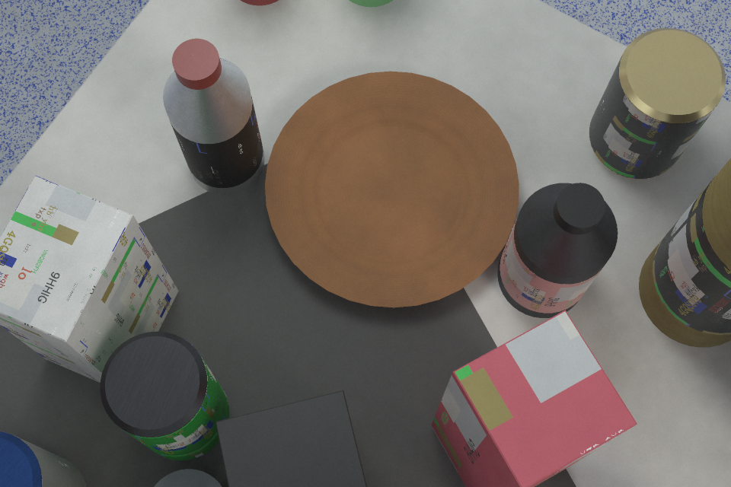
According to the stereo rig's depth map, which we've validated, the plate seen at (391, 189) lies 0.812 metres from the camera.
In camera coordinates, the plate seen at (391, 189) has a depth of 0.812 metres.
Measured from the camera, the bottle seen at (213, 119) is 0.699 metres away.
